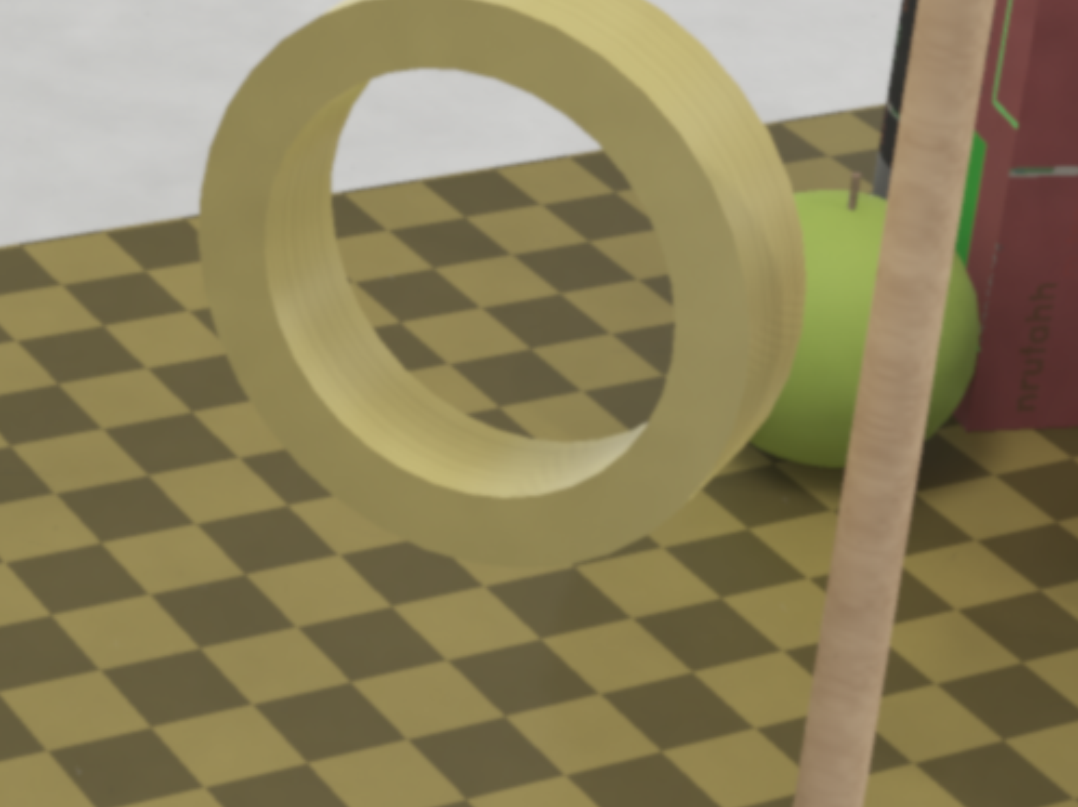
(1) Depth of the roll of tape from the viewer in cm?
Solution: Around 70cm
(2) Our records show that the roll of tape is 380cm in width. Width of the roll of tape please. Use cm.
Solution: 380cm can't be right. It looks like about 10cm.
